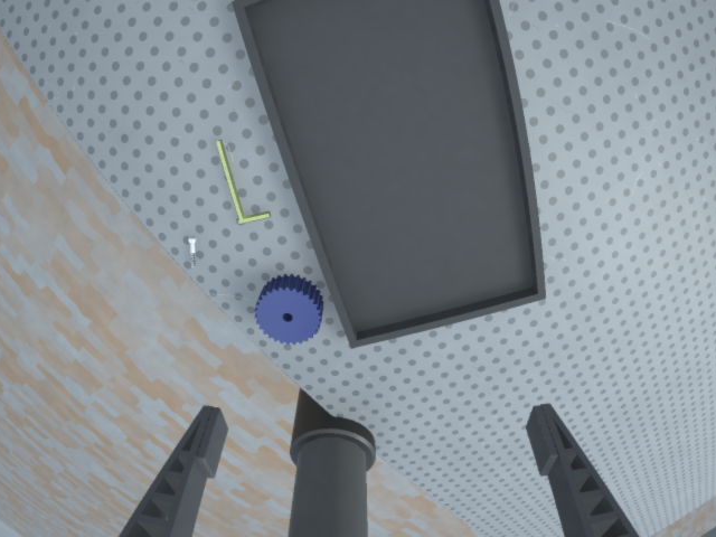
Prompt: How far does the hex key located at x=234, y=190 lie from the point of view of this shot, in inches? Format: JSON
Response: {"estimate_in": 11.8}

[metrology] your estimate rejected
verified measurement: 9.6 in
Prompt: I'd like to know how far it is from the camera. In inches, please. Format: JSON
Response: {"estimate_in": 9.6}

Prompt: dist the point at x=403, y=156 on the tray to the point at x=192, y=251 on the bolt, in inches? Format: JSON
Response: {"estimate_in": 5.7}

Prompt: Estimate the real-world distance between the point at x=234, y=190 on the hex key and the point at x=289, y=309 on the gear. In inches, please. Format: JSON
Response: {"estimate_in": 3.2}

